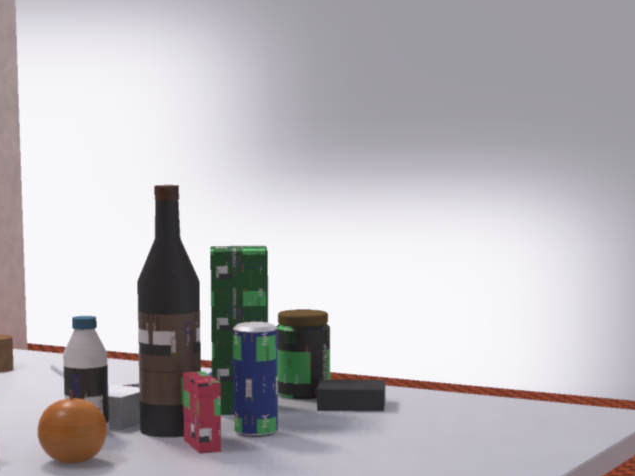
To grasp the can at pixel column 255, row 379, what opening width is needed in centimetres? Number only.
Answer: 5
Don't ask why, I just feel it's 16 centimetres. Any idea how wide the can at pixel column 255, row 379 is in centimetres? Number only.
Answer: 5
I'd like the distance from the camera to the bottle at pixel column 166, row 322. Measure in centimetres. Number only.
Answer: 192
